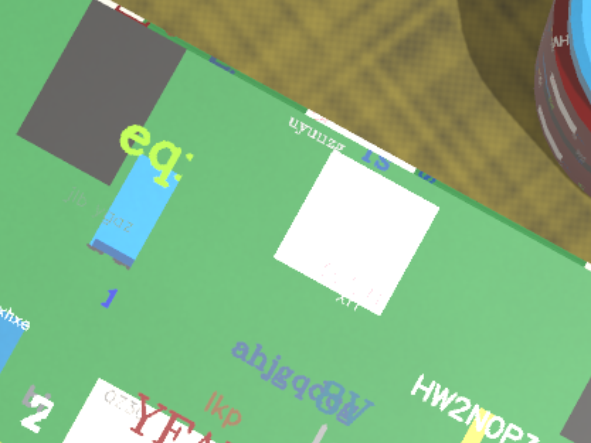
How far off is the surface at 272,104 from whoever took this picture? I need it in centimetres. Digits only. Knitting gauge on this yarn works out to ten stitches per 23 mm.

37.7

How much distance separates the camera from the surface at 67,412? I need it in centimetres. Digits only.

37.5

